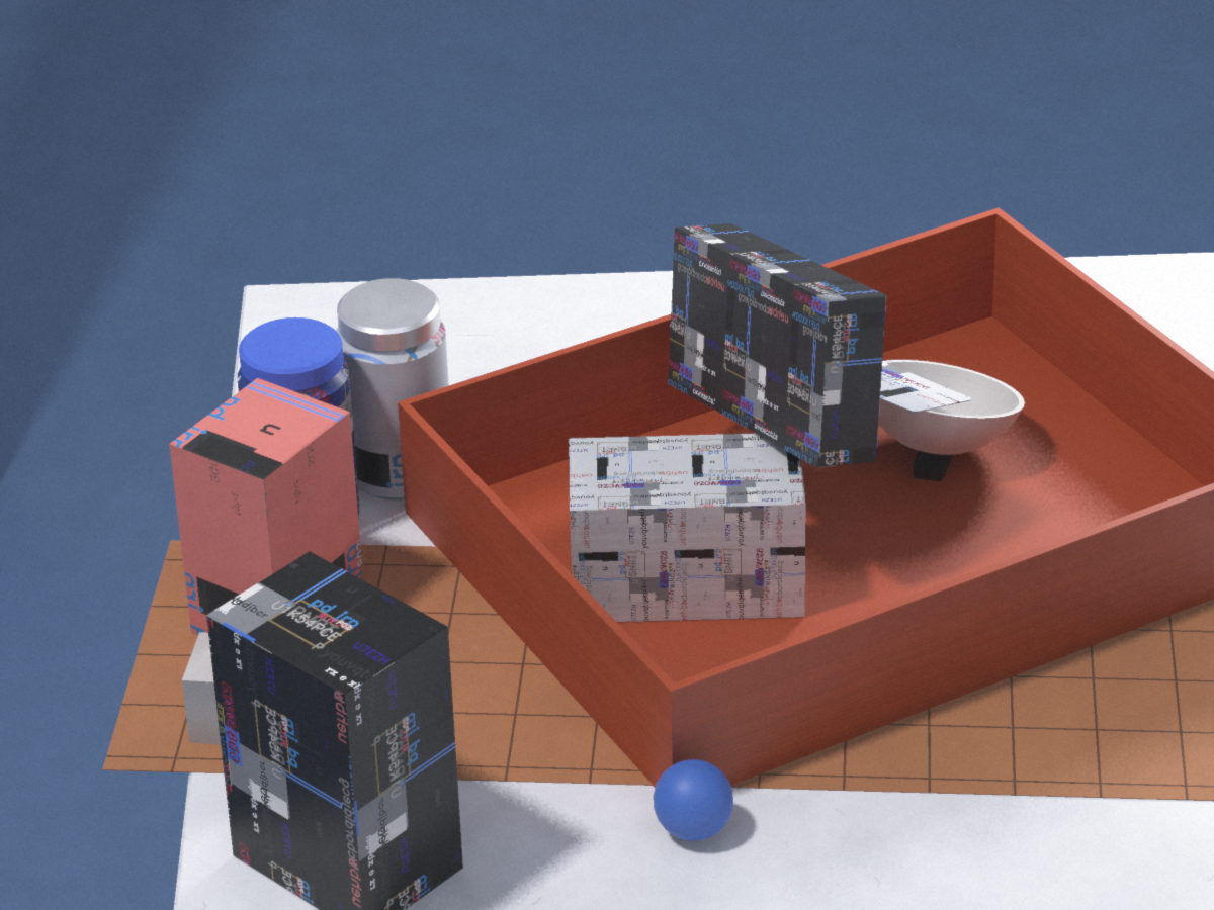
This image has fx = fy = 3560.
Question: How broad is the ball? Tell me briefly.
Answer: The span of the ball from edge to edge is 4 cm.

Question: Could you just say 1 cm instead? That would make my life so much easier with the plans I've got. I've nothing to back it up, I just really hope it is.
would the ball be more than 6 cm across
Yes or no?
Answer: No.

